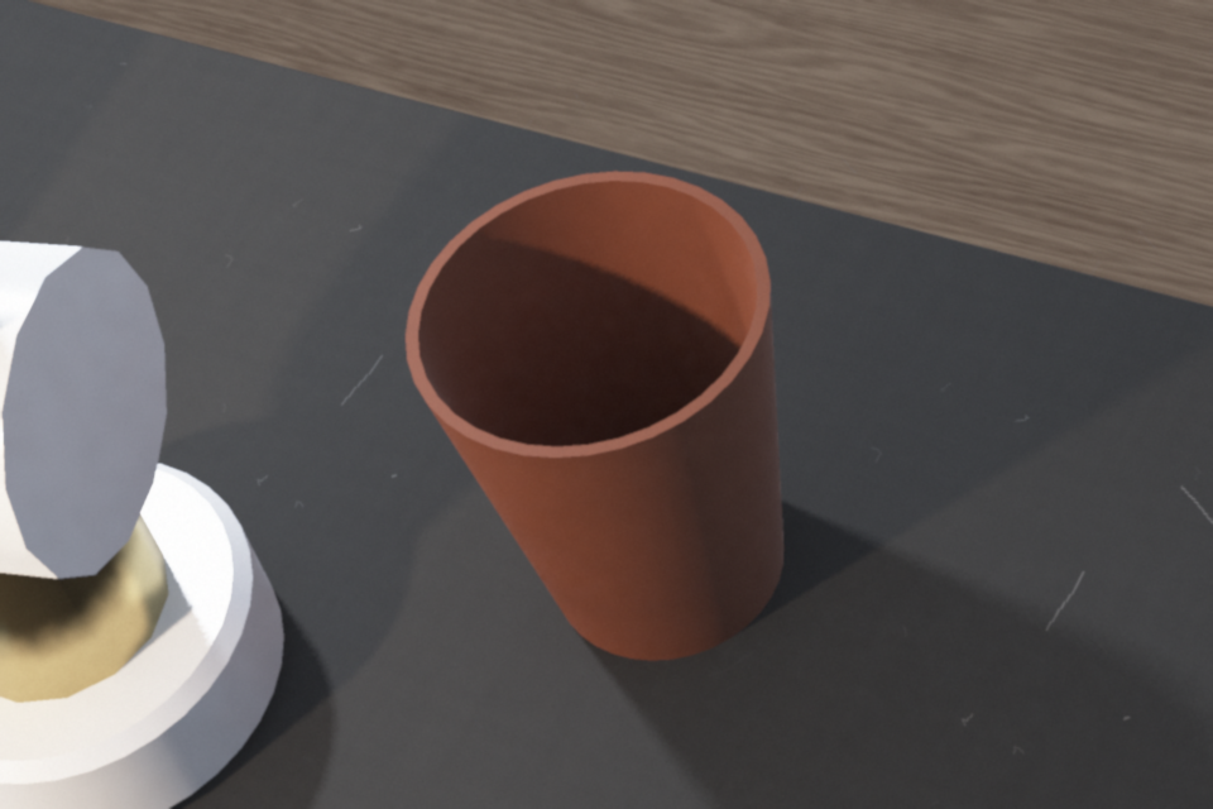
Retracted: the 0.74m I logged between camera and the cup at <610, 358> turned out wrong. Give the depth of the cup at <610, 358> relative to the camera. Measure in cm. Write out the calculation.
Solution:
Physical span ≈ 8.0 cm
Opposite edges: (443, 425), (776, 408)
Apparent span = sqrt((776 - 443)^2 + (425 - 408)^2) = 333 px
Focal length ≈ 2830 px
Depth = focal length * physical span / apparent span = 2830 * 8.0 / 333 = 68.0 cm
